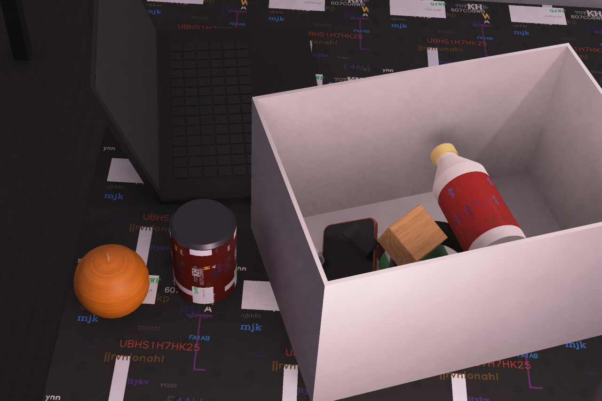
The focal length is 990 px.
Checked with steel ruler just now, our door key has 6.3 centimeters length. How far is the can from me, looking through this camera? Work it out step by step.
Actual size ≈ 12.5 cm
Opposite edges: (202, 198), (203, 304)
Apparent size = √((203 − 202)² + (304 − 198)²) = 106 px
Distance from the camera = focal length × actual size / apparent size = 990 × 12.5 / 106 = 116.7 cm
